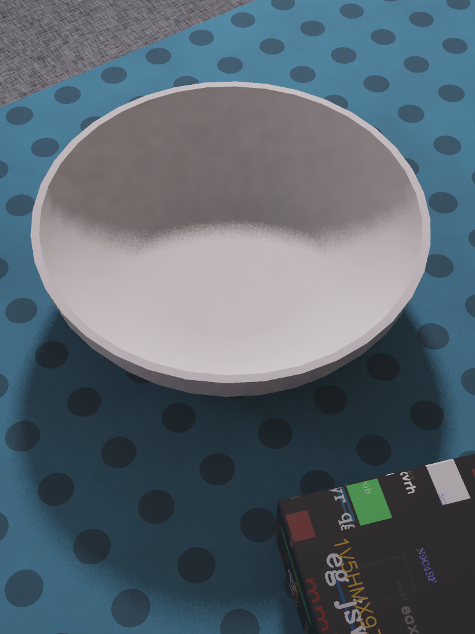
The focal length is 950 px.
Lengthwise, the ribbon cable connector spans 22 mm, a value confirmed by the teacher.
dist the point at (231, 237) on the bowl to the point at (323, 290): 45 mm
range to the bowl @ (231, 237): 388 mm
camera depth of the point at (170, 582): 307 mm
